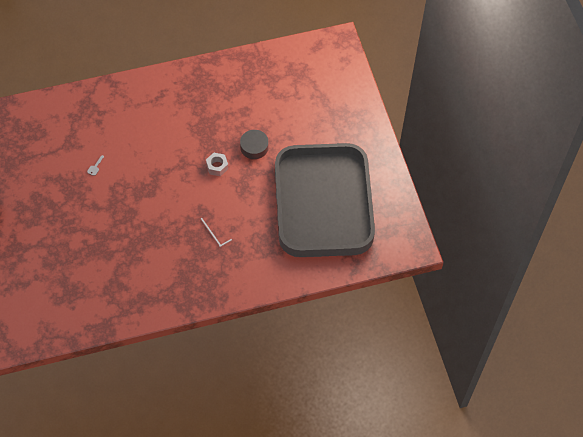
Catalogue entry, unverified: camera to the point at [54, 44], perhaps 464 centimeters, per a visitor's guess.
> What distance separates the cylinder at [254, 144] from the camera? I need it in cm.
Looks like 236 centimeters.
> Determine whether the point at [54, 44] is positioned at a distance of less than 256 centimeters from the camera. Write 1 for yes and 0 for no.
0
